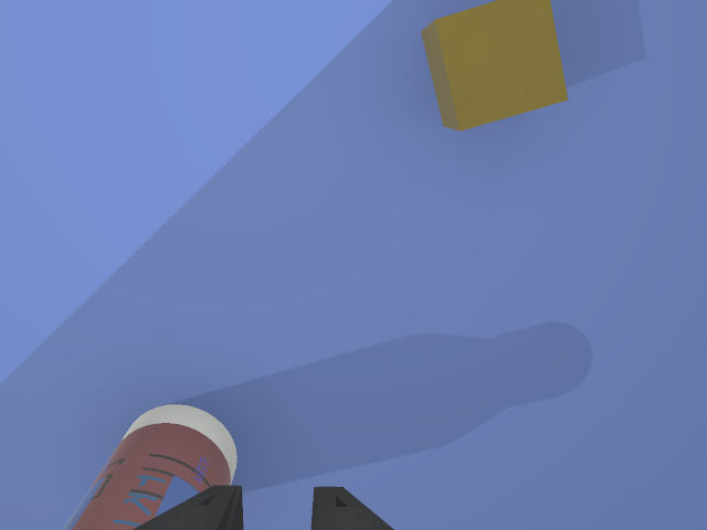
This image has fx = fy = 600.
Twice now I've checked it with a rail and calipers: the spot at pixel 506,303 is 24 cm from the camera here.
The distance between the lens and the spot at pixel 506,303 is 24 cm.
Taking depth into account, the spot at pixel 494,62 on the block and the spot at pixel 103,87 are 14 cm apart.
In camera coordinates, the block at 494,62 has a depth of 18 cm.
